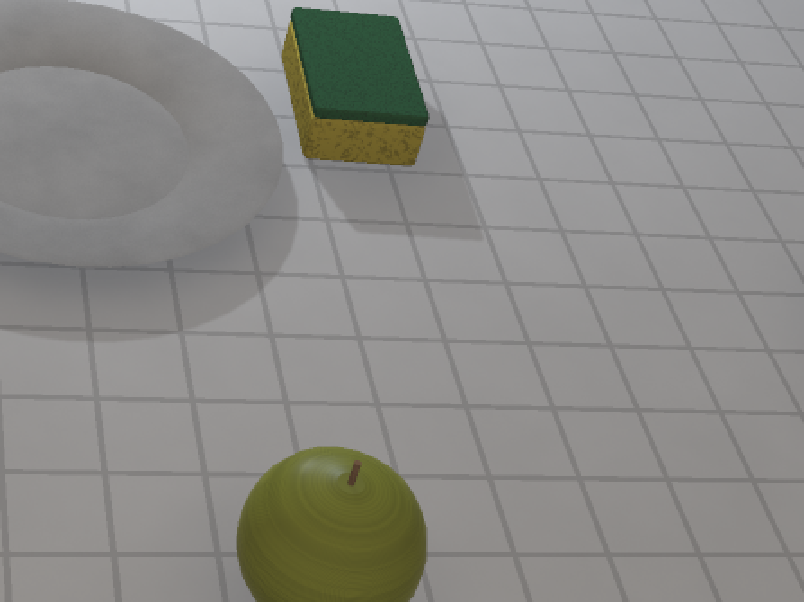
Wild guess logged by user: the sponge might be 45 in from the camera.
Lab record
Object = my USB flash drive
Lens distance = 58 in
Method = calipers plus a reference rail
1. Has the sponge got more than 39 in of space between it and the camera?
no
